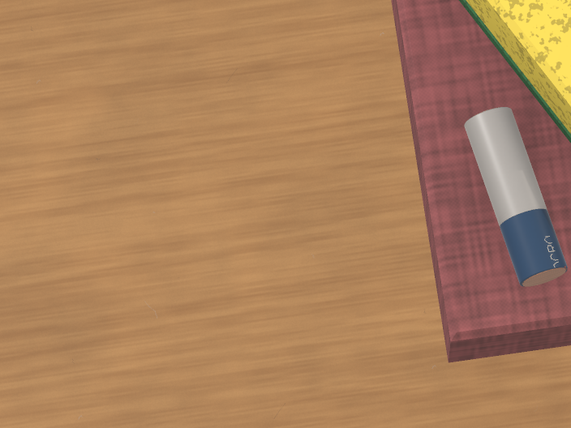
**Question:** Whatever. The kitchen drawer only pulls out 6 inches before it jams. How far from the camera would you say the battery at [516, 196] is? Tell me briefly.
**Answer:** Around 33.9 inches.

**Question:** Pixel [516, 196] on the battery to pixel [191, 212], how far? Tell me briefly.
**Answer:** My estimate is 35.8 inches.

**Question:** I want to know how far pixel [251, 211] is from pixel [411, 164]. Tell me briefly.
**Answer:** ~3.8 inches

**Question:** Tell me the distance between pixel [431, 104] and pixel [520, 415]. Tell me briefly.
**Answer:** My estimate is 33.8 inches.

